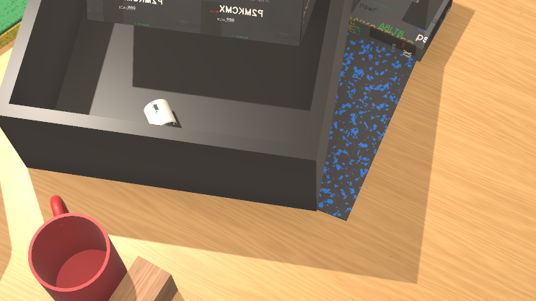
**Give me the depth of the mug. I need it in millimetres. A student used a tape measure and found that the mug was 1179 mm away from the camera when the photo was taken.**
1179 mm

